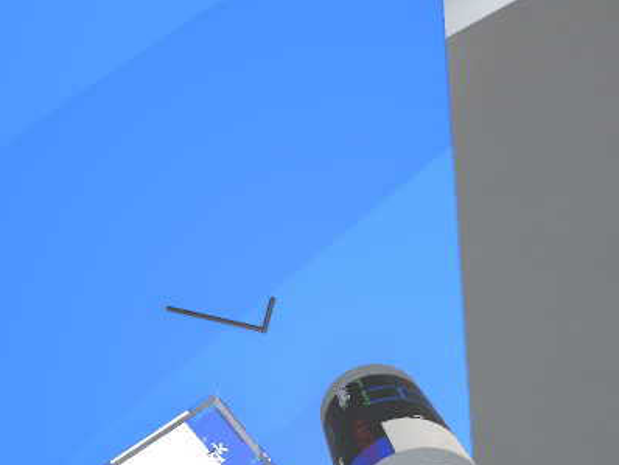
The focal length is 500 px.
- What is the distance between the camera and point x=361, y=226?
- 30.9 centimeters.
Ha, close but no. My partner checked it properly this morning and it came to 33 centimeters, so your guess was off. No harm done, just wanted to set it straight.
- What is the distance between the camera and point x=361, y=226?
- 33 centimeters.
